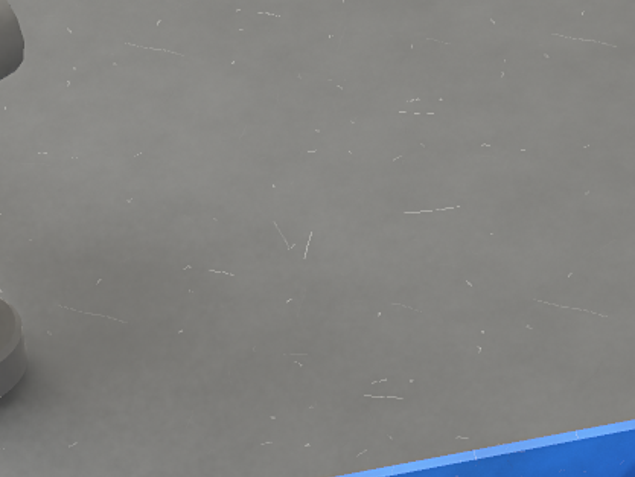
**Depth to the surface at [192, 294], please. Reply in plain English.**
Maybe 2.31 meters.

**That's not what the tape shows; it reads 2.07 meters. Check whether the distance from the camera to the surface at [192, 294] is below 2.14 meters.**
Yes

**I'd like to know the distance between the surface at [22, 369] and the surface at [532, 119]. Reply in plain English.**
I get 0.4 meters.

